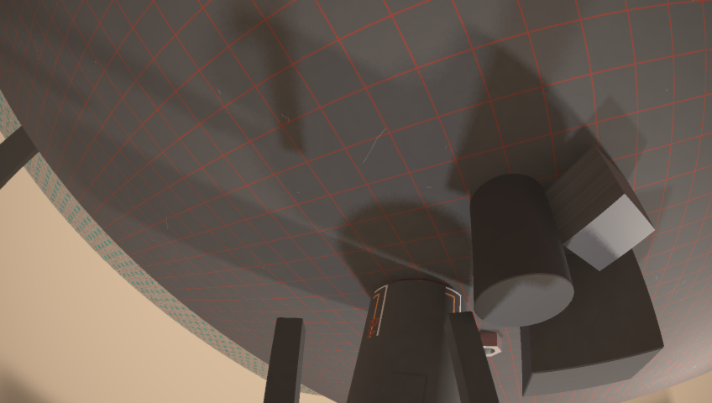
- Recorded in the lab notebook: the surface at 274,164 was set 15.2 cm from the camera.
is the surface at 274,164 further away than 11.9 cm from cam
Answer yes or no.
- yes
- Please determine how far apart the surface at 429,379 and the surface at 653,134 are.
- 16 cm
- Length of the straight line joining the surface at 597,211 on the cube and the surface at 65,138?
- 35.4 cm
